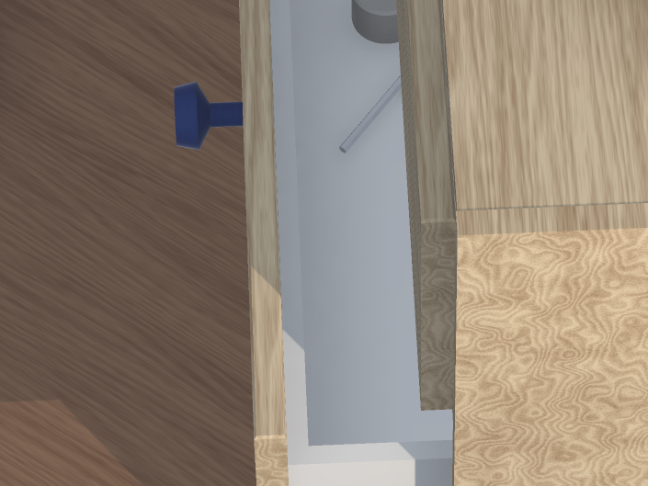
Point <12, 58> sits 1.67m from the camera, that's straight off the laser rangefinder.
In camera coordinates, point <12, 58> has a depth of 1.67m.
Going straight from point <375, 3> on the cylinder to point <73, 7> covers 0.21m.
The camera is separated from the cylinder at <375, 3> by 1.5m.
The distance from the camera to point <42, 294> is 1.61m.
